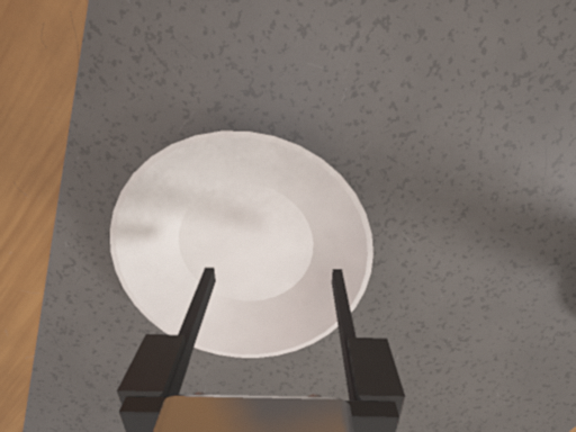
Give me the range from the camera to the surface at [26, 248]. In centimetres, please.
roughly 21.6 cm
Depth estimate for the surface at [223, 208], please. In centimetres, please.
roughly 19.8 cm
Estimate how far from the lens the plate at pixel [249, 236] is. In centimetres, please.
roughly 20.5 cm
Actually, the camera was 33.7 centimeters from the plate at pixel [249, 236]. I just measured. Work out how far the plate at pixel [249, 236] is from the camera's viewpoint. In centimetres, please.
33.7 cm
